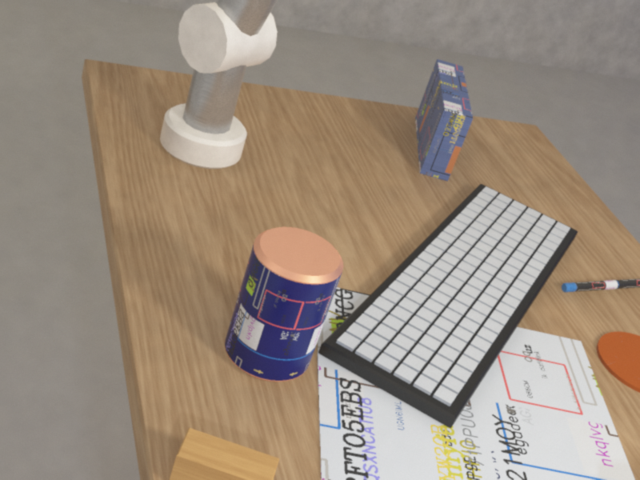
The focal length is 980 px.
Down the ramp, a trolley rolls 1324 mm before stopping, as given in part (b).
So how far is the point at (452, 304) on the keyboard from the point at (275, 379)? 225 mm.
